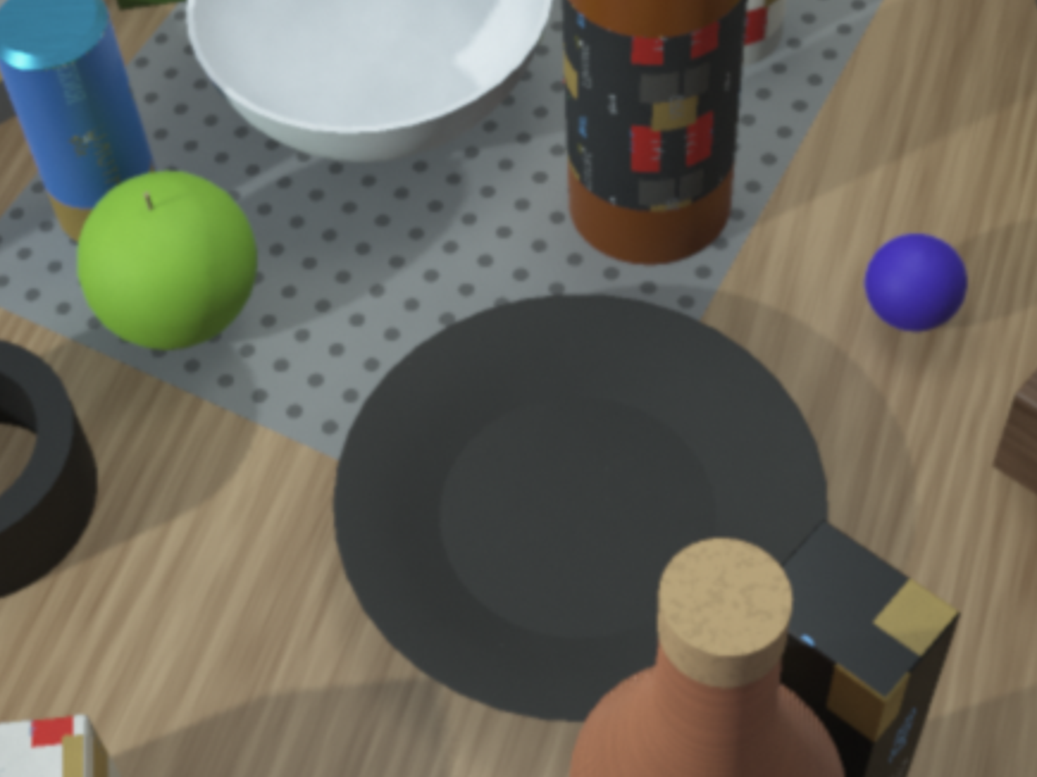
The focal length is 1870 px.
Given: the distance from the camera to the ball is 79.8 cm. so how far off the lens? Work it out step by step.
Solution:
Depth = 79.8 cm (your figure)
There's nothing to calculate: the depth is 79.8 cm.
